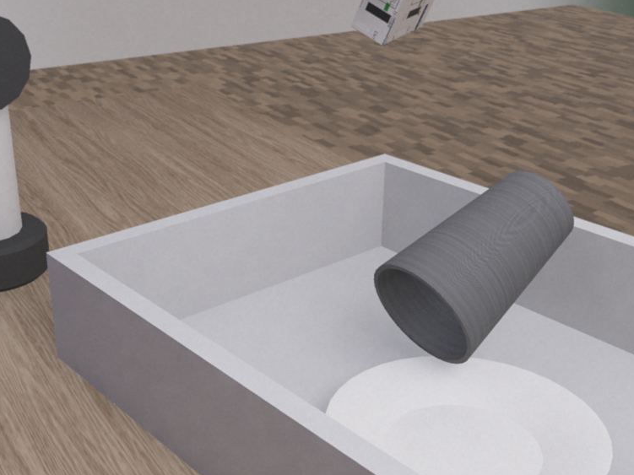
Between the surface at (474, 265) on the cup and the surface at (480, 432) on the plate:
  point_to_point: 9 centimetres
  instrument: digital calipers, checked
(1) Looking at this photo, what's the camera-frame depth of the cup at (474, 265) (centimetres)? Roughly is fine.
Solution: about 52 centimetres
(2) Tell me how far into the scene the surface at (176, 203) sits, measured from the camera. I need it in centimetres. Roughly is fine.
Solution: about 84 centimetres
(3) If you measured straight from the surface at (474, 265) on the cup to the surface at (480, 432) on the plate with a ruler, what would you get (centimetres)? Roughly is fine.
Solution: 9 centimetres
